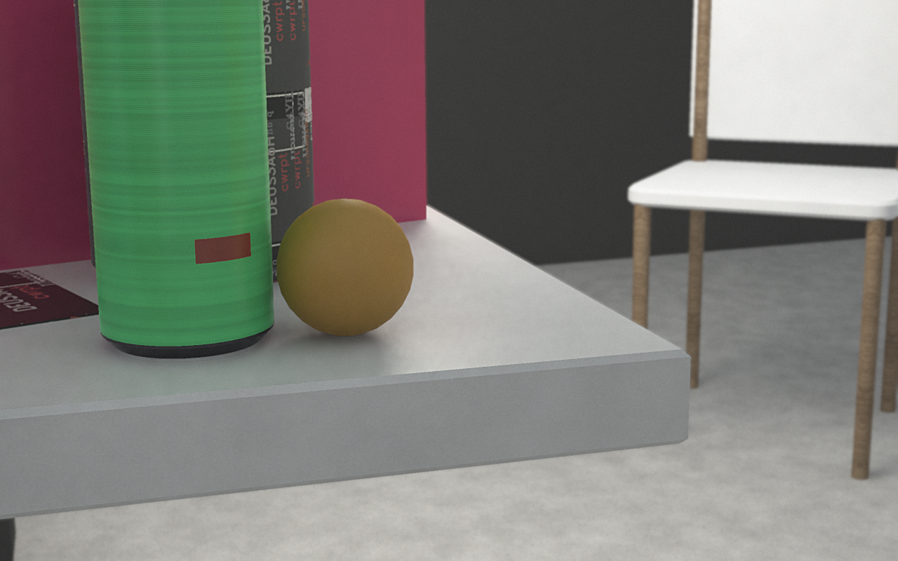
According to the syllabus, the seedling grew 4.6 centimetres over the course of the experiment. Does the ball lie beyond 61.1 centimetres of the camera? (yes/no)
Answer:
no
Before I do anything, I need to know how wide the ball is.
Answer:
roughly 4.2 centimetres
